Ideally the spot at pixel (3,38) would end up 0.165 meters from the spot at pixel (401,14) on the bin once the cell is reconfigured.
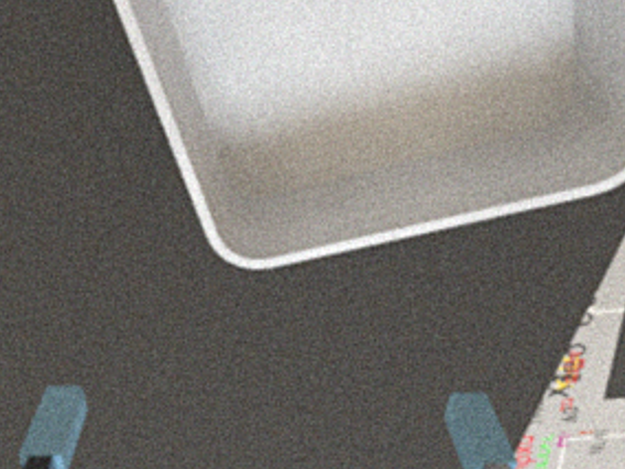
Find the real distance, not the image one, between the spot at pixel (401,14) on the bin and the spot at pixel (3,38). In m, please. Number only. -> 0.187
